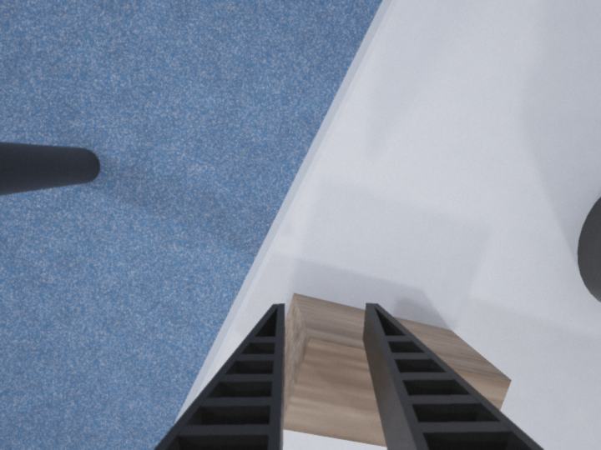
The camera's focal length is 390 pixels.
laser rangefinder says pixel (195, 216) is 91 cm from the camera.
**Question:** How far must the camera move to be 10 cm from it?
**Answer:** 81 cm

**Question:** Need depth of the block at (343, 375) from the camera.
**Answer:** 11.5 cm

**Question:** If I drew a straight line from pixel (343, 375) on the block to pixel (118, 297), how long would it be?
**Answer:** 92.2 cm

